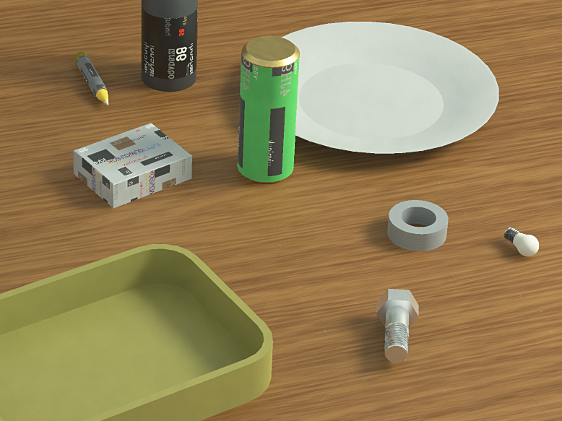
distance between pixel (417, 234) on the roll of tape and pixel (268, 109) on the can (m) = 0.18
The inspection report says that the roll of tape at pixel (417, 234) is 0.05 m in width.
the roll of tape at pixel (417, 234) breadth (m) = 0.05
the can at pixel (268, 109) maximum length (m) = 0.13
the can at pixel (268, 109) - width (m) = 0.05
